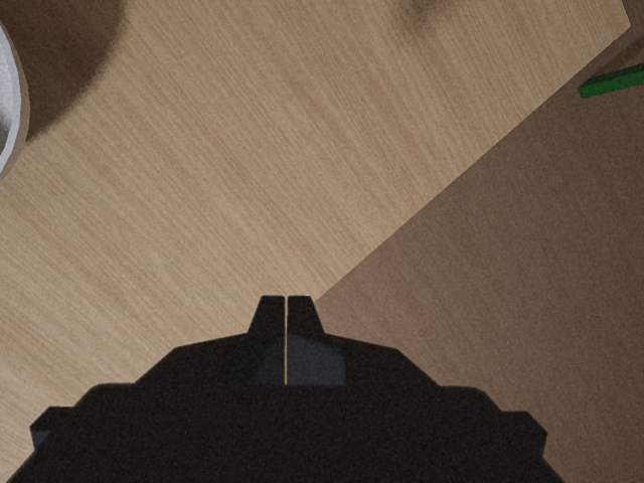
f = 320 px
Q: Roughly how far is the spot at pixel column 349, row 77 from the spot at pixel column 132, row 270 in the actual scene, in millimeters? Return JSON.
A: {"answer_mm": 186}
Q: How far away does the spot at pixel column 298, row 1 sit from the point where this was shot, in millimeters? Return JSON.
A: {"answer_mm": 195}
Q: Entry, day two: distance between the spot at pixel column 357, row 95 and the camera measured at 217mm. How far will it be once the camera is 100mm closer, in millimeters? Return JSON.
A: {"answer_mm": 117}
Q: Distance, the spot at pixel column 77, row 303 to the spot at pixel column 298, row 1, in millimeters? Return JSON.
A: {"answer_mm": 230}
